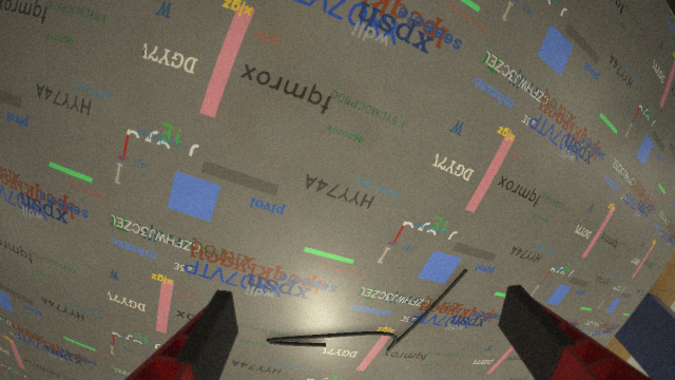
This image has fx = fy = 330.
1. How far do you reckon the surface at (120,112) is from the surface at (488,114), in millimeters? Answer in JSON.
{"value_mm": 228}
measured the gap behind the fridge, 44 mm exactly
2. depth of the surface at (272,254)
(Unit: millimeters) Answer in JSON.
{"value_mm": 219}
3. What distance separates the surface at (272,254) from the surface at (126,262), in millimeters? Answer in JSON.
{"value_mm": 110}
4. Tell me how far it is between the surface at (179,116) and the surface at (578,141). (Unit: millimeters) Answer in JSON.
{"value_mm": 291}
